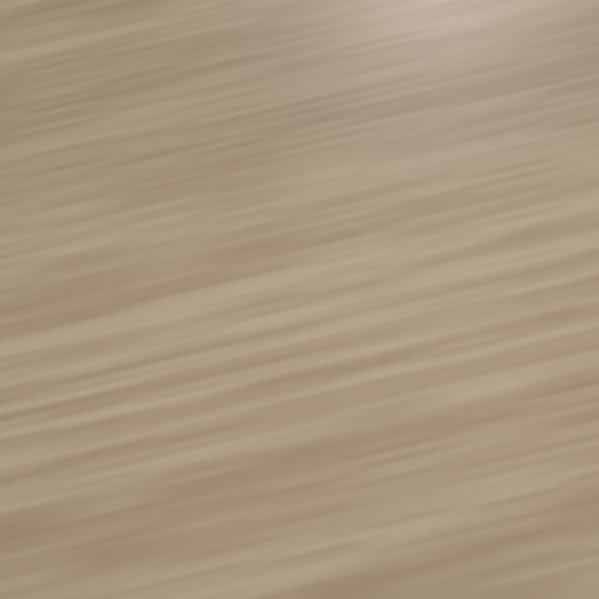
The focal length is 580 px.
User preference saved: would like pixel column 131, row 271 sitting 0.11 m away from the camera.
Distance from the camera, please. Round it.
0.13 m
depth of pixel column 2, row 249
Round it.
0.14 m
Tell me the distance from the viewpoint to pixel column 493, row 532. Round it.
0.1 m
